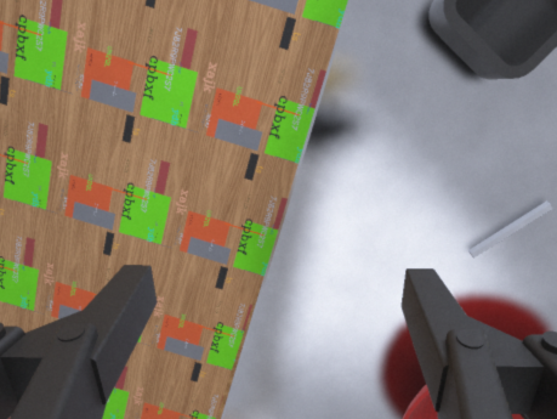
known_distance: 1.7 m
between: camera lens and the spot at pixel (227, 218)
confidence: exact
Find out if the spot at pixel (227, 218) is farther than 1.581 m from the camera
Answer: Yep.
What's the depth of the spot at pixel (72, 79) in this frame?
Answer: Approx. 1.616 m.
